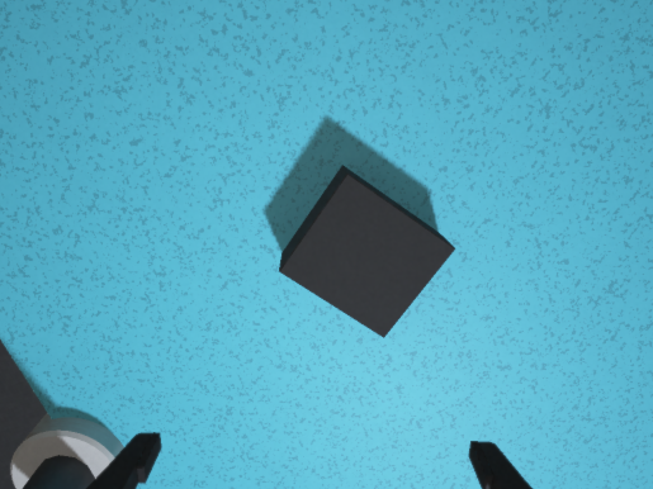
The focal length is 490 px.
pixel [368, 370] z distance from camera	38.5 cm
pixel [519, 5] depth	32 cm
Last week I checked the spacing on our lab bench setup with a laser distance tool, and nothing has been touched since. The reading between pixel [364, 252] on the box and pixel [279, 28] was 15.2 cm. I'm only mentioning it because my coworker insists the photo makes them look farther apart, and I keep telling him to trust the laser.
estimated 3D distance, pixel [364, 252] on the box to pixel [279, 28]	15.2 cm
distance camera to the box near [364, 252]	31.4 cm
